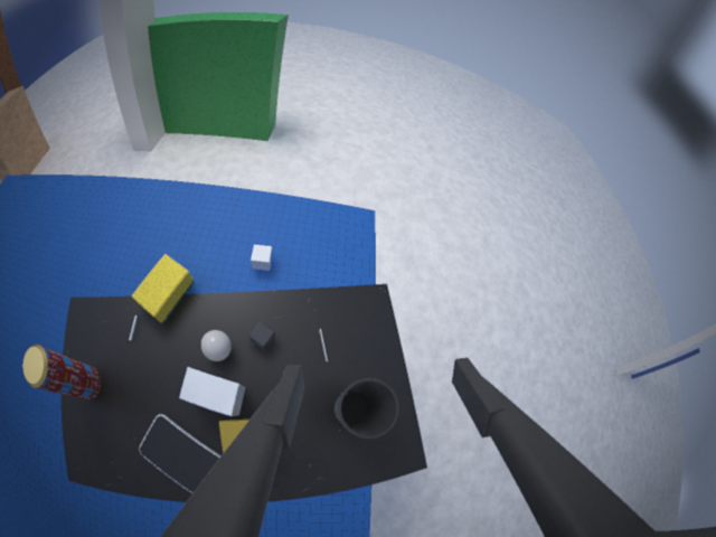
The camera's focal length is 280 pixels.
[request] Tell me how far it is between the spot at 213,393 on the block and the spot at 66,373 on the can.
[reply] Around 21 centimetres
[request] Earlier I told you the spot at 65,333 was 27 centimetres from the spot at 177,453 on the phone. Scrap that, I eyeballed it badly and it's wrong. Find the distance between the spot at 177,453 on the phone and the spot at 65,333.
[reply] Around 28 centimetres
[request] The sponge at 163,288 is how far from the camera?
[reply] Around 34 centimetres
